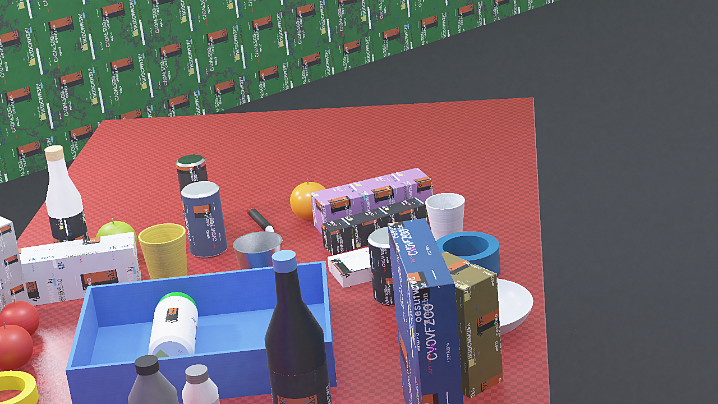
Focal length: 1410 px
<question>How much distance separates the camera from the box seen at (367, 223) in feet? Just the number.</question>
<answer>8</answer>
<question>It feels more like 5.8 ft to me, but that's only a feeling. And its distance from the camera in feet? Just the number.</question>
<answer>8</answer>
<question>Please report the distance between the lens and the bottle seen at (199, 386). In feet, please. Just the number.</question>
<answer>6.2</answer>
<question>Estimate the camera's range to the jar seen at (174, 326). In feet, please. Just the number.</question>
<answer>6.9</answer>
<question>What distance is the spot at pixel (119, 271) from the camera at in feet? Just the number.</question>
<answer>7.7</answer>
